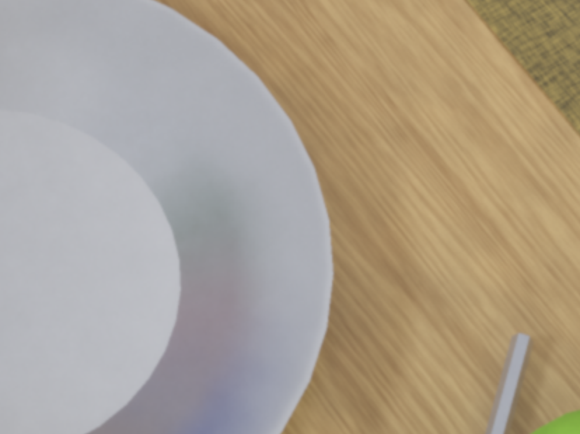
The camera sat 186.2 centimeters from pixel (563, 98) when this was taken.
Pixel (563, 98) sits 186.2 centimeters from the camera.
